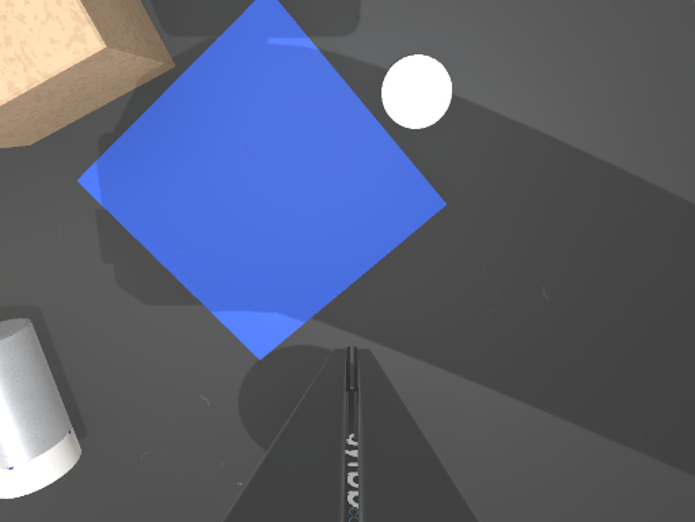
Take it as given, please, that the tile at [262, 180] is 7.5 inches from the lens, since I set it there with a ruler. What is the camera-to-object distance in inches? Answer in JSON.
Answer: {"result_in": 7.5}
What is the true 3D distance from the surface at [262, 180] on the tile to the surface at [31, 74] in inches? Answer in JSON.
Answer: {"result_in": 3.1}
